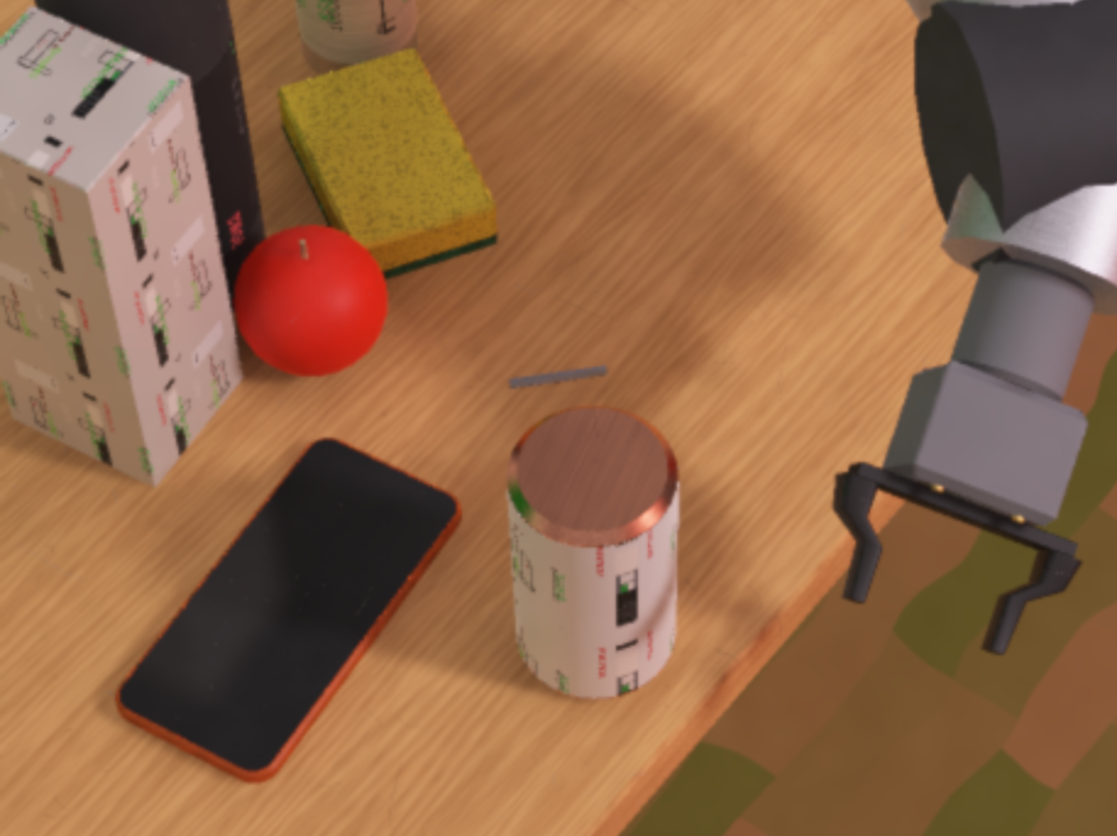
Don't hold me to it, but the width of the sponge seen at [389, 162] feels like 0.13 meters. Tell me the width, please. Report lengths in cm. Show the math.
Distance: about 139.0 cm
Edges: (316, 199), (457, 133)
Span in the image = sqrt((457 - 316)^2 + (199 - 133)^2) = 156 px
Focal length: about 3080 px
Physical span = distance * span in the image / focal length = 139.0 * 156 / 3080 = 7.0 cm
